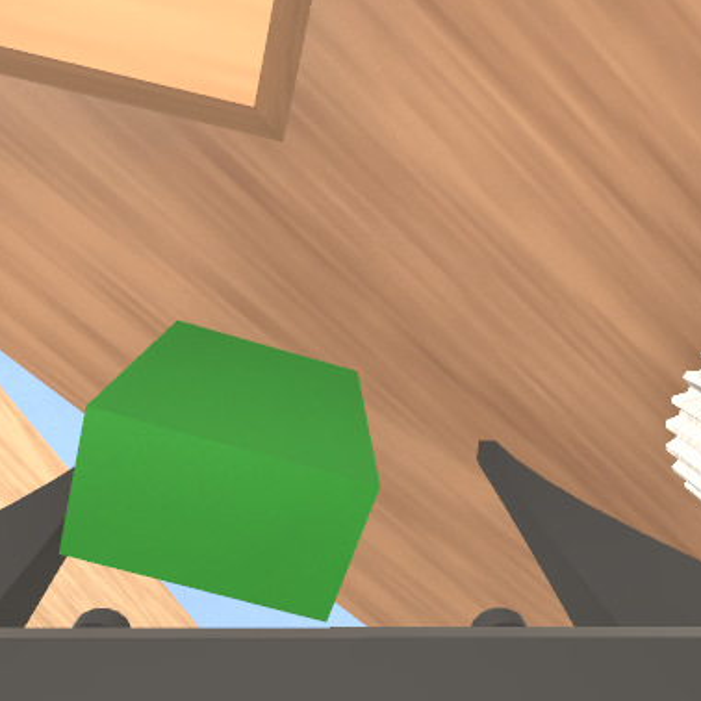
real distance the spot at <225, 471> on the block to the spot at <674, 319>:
4 in.
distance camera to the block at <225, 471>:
2 in.
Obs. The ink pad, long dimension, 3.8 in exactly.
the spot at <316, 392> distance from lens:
3 in.
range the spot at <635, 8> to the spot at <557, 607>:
5 in.
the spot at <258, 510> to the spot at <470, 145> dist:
3 in.
